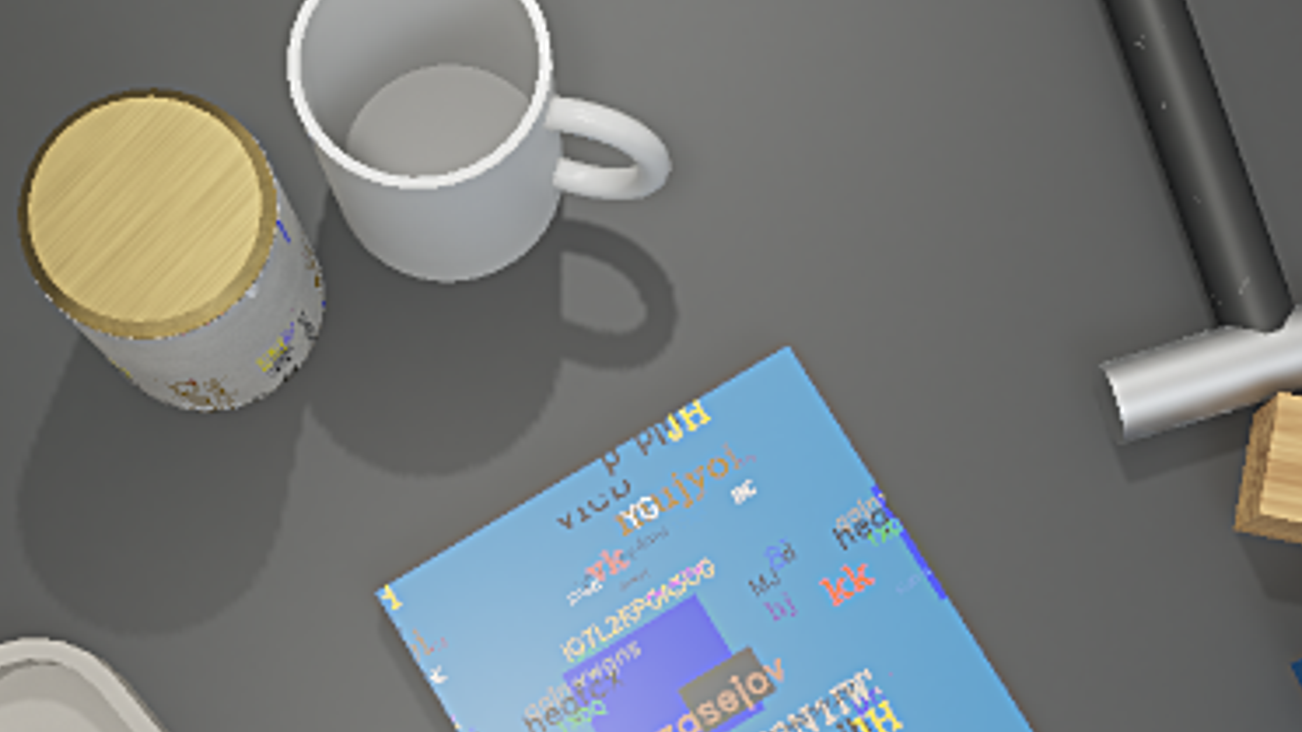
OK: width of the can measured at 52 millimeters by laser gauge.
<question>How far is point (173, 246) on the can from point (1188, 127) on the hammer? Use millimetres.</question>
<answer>241</answer>
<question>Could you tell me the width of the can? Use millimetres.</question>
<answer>52</answer>
